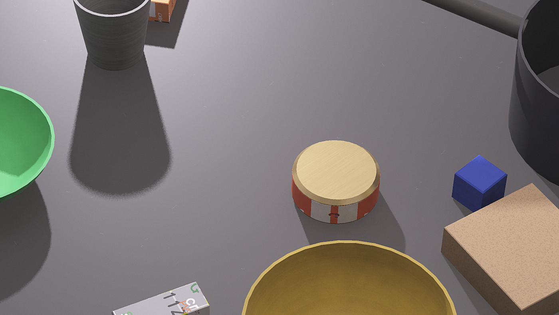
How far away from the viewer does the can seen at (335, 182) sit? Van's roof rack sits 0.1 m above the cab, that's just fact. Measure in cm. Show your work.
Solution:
Real span: about 8.4 cm
Endpoints: (292, 180), (379, 183)
Span in pixels = sqrt((379 - 292)^2 + (183 - 180)^2) = 87 px
Focal length: about 1850 px
Depth = focal length * real span / span in pixels = 1850 * 8.4 / 87 = 178.6 cm
